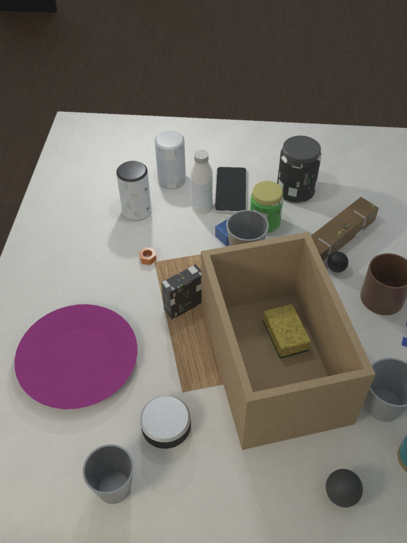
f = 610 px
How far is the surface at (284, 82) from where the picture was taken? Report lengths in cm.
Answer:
280.8
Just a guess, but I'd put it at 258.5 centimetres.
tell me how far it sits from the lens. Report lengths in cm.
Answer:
280.8
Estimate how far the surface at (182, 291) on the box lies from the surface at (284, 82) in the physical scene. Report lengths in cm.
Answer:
194
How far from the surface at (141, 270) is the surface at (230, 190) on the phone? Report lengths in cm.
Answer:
30.2
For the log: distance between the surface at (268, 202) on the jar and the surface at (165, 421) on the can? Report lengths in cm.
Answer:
50.2
